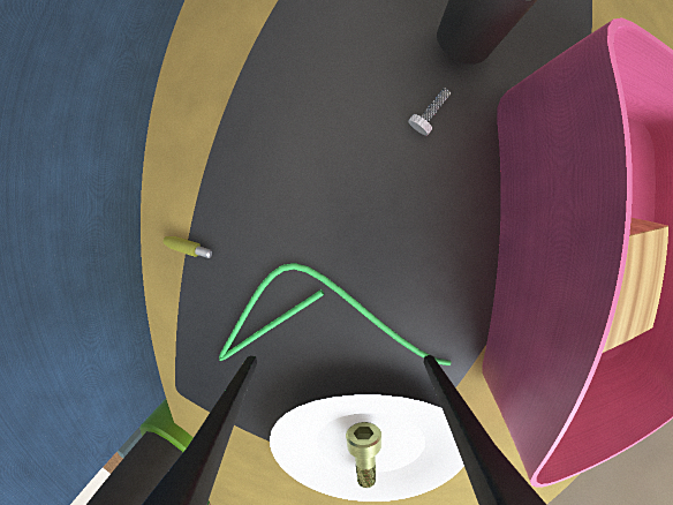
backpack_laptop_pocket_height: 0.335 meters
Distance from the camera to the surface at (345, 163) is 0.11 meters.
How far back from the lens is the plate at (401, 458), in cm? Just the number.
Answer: 14.3
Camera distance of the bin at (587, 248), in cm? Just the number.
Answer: 4.9
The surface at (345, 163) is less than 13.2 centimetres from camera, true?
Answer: Yes
